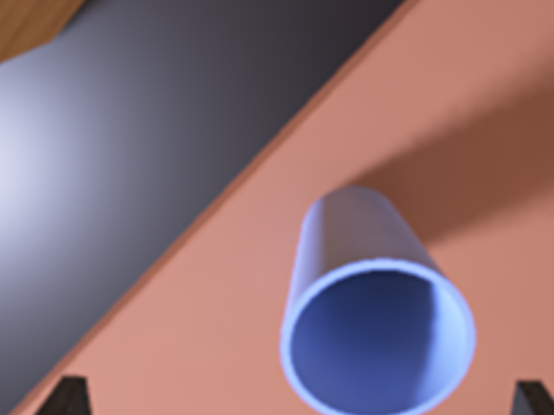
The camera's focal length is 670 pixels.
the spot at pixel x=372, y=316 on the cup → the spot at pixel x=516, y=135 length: 11 centimetres.
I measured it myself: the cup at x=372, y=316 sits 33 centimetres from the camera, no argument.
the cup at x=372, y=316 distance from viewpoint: 33 centimetres.
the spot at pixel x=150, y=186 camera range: 136 centimetres.
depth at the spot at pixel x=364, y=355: 30 centimetres.
